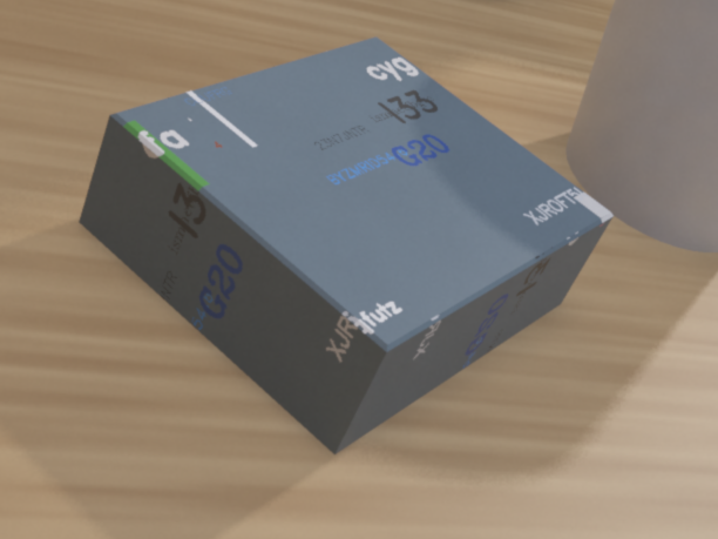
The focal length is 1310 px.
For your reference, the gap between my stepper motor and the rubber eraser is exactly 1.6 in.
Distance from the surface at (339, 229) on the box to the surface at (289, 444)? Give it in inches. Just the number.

1.7

